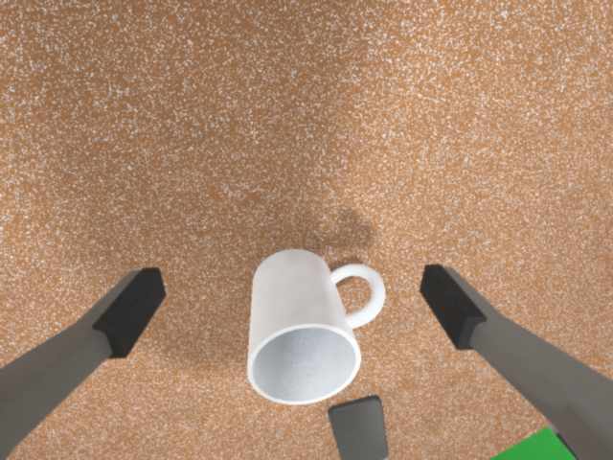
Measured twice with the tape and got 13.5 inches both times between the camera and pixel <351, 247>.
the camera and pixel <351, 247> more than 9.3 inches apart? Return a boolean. True
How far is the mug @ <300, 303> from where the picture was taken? 9.7 inches.
